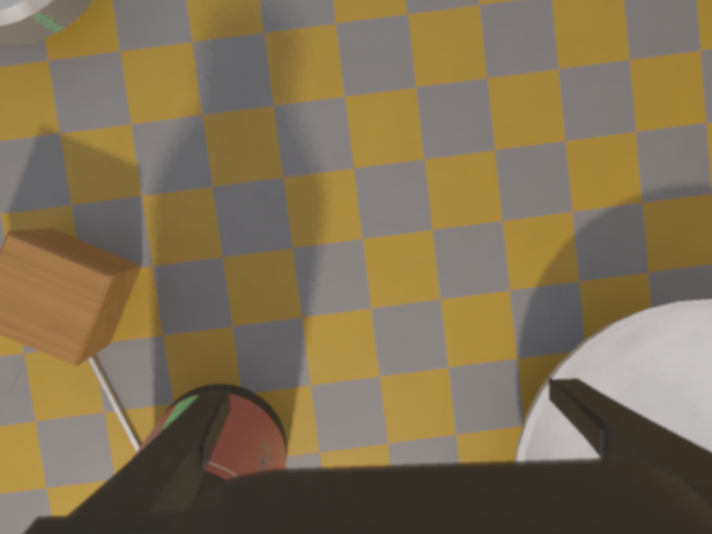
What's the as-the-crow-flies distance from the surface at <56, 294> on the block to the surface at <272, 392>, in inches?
around 4.1 inches
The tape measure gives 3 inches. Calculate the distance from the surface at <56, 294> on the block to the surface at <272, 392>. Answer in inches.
3 inches
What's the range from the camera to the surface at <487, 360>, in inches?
around 9 inches
